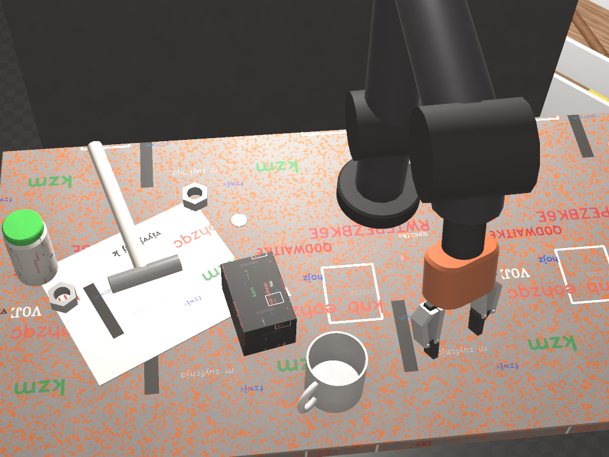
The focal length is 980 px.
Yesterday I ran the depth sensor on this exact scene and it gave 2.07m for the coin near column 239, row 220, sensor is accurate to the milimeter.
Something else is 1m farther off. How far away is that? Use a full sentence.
It works out to 3.07m.
